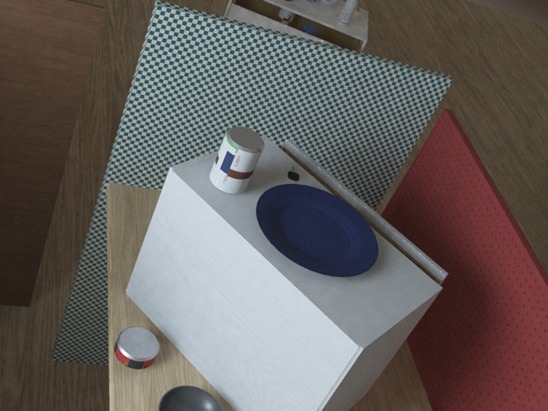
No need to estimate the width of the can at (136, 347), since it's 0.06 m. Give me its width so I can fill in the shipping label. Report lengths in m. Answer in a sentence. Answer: The can at (136, 347) measures 0.06 m across.
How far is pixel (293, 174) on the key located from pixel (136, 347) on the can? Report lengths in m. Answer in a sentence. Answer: A string stretched from pixel (293, 174) on the key to pixel (136, 347) on the can would measure 0.33 m.
